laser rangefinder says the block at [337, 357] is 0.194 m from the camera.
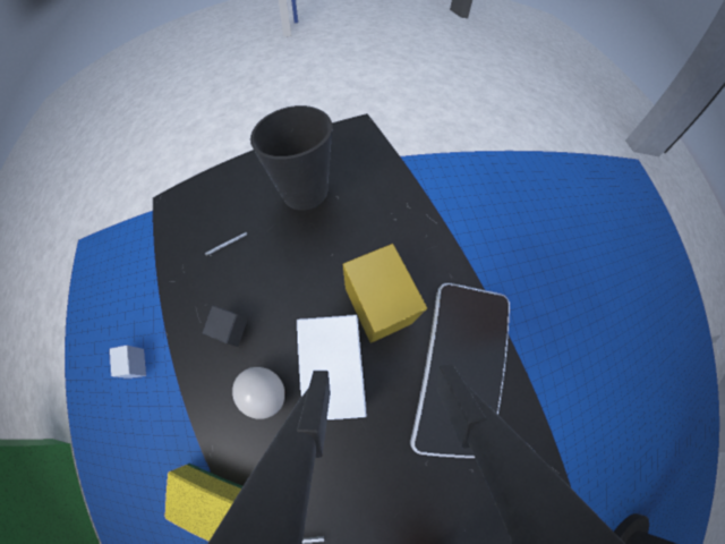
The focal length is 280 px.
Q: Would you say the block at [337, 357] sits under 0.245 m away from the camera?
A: yes
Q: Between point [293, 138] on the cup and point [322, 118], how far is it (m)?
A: approx. 0.048 m
